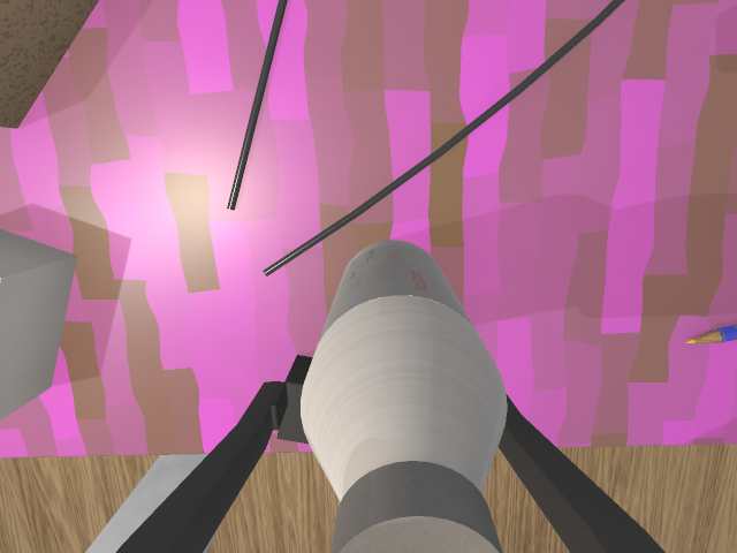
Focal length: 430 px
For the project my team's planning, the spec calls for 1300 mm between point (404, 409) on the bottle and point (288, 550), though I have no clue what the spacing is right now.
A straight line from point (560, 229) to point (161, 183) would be 214 mm long.
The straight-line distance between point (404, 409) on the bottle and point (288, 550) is 1397 mm.
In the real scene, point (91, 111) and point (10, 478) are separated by 1460 mm, point to point.
